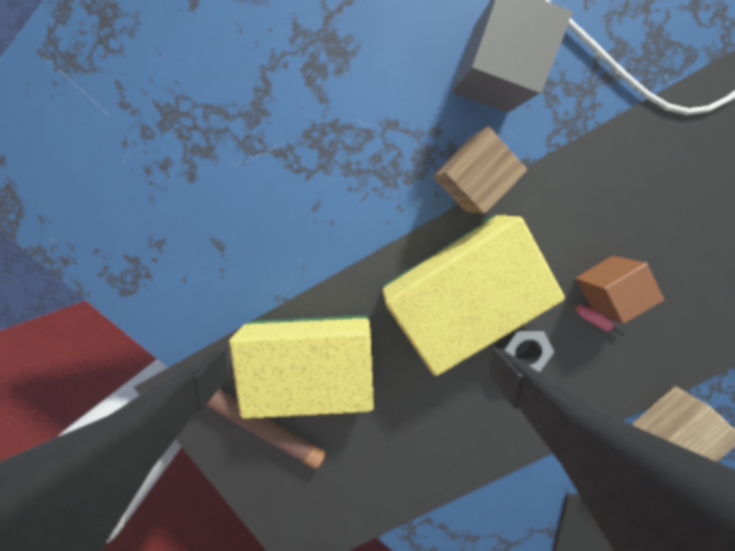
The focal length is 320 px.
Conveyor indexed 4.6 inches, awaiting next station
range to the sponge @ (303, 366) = 8.4 inches
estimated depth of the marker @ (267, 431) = 9.7 inches
